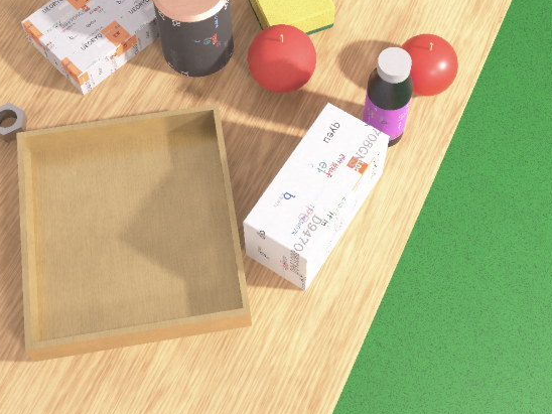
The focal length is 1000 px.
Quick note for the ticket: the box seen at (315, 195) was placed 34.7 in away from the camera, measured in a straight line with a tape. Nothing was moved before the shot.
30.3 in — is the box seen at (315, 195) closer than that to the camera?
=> no
